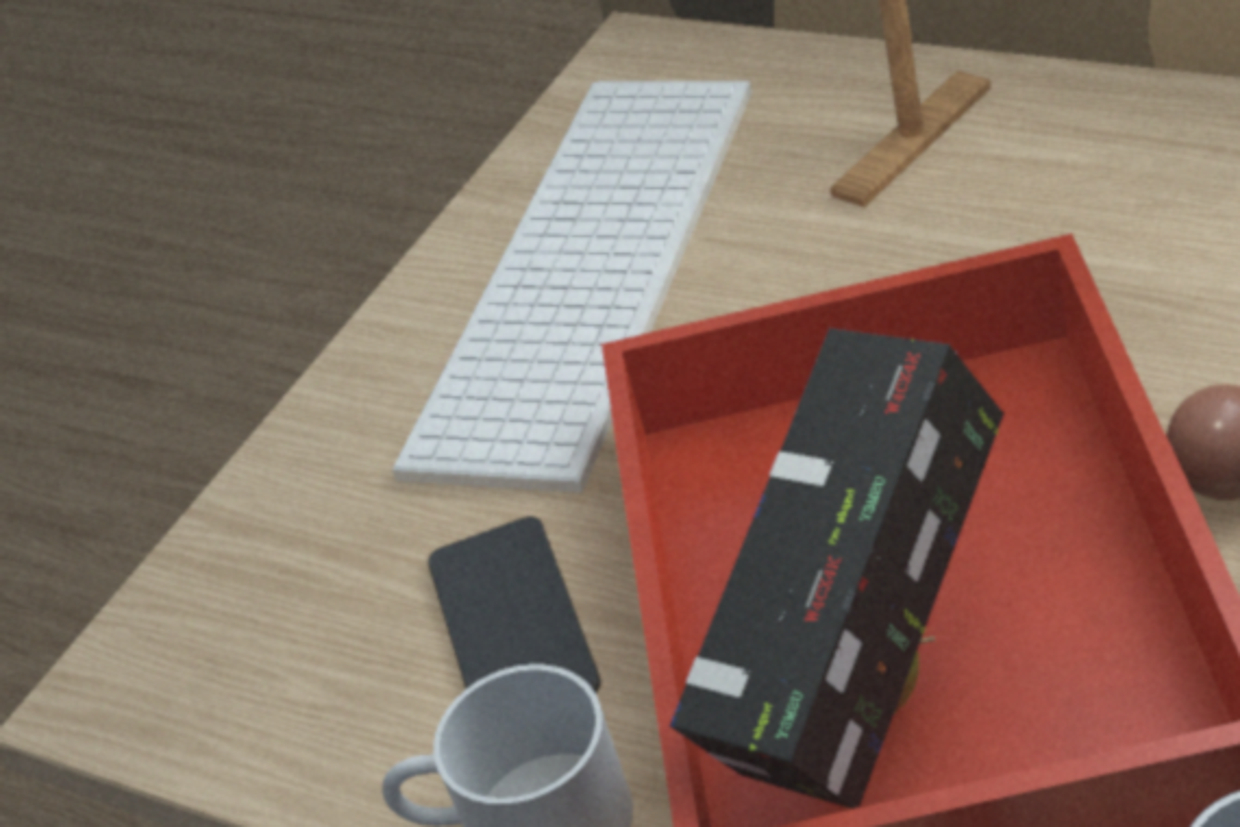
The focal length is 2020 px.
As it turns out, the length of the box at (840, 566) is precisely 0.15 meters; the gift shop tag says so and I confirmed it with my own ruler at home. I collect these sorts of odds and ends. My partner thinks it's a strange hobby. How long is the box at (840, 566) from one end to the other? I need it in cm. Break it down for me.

Real size ≈ 15.0 cm, as given
There's nothing to calculate: the length is 15.0 cm.
